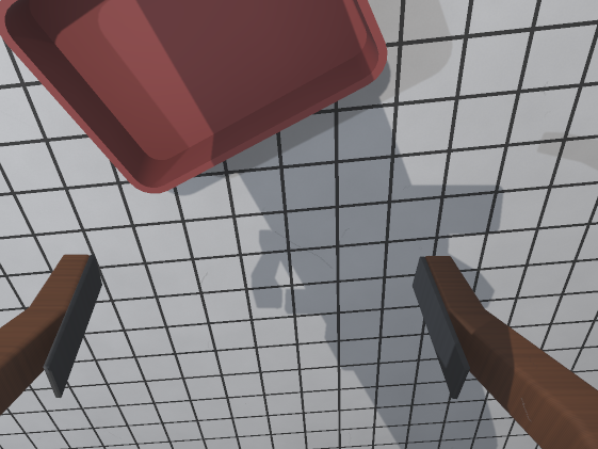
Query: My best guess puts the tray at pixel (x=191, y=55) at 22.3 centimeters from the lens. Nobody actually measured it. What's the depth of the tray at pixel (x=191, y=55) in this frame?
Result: 22.2 centimeters
